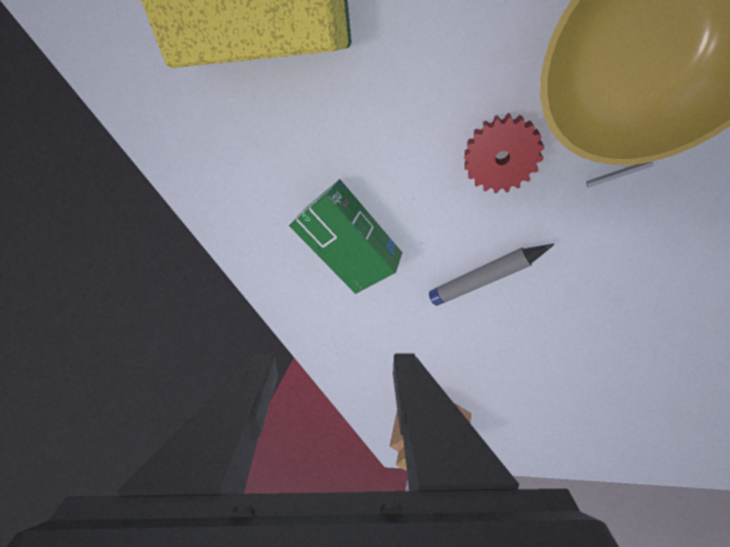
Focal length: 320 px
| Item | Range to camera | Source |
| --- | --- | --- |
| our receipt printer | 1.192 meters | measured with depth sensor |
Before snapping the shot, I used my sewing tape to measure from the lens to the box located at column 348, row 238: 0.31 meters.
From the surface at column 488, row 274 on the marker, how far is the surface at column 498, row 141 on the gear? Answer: 0.125 meters.
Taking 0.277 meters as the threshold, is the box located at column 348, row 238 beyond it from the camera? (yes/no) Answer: Yes.
